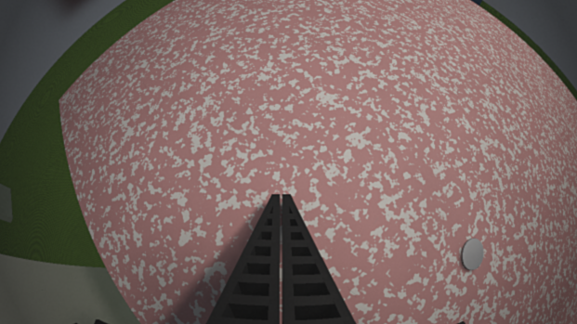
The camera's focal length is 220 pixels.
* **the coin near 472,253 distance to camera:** 0.09 m.
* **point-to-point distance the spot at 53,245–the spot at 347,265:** 2.04 m.
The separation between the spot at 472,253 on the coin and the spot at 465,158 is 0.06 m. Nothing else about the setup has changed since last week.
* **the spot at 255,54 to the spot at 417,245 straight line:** 0.16 m.
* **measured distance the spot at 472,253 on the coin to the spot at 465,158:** 0.06 m.
